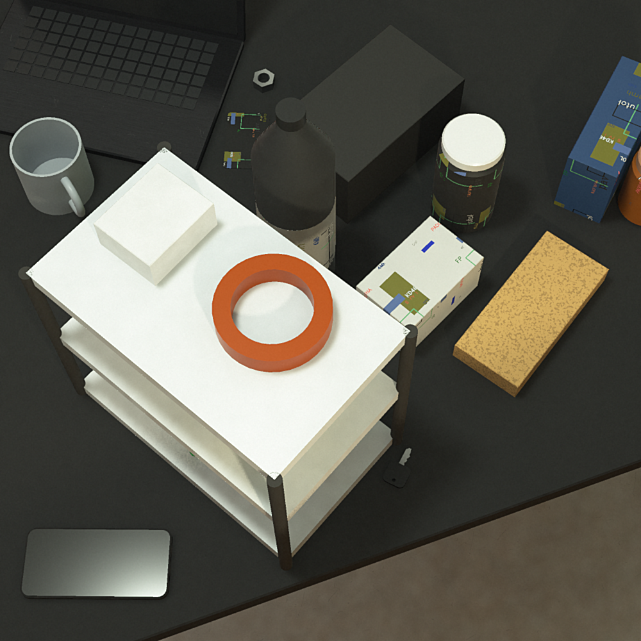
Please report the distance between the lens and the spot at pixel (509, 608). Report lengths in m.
Estimated at 2.07 m.

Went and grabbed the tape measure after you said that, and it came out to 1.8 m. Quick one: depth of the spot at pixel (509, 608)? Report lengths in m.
From what you told me, 1.8 m.

